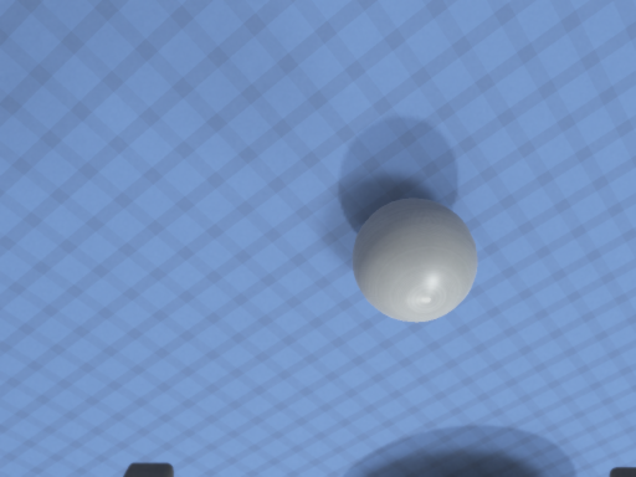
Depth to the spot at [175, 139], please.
18.8 centimeters.

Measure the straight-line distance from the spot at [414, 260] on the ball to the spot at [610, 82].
9 centimeters.

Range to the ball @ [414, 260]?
17.4 centimeters.

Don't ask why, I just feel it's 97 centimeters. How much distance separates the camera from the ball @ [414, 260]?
17.4 centimeters.

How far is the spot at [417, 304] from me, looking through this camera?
17.9 centimeters.

